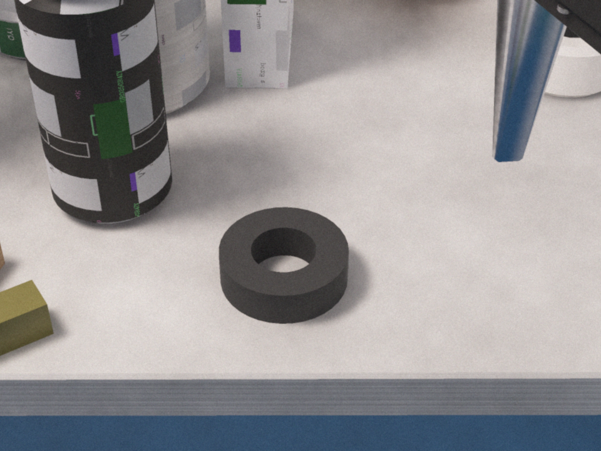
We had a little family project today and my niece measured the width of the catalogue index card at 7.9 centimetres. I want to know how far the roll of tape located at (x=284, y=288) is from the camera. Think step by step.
Physical span ≈ 6.2 cm
Edges: (219, 265), (347, 265)
Span in pixels = 347 - 219 = 128 px
Focal length ≈ 1090 px
Distance = focal length * physical span / span in pixels = 1090 * 6.2 / 128 = 52.8 cm
